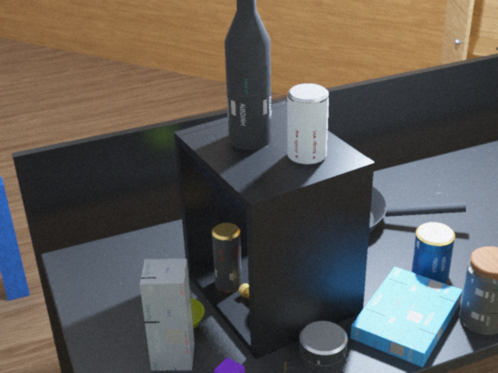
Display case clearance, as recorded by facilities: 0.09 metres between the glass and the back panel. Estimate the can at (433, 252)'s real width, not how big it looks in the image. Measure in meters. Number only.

0.07

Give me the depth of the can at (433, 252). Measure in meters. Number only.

1.45

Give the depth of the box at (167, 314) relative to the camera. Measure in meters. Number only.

1.26

